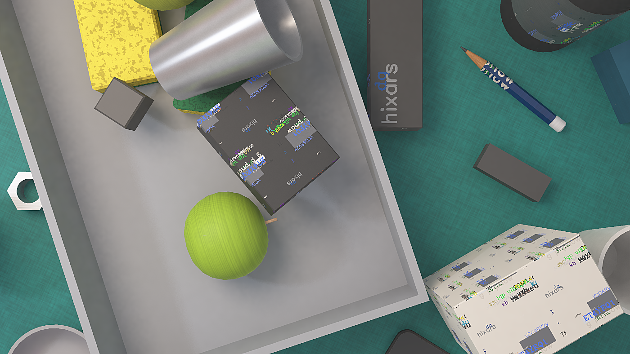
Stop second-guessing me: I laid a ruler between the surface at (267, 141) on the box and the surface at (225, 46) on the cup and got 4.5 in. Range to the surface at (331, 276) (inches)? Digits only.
38.2
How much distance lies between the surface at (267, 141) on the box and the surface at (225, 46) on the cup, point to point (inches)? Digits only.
4.5
